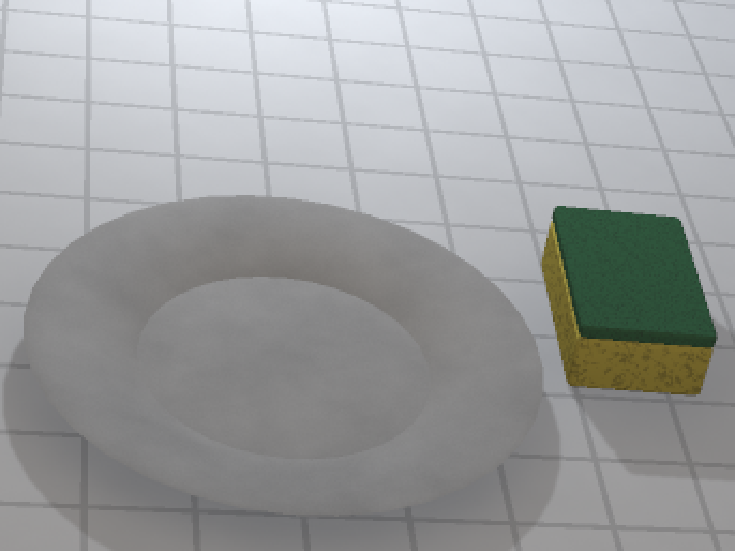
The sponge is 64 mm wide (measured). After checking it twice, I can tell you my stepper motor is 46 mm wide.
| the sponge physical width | 64 mm. |
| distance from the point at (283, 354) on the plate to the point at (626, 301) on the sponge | 137 mm. |
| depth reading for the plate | 819 mm. |
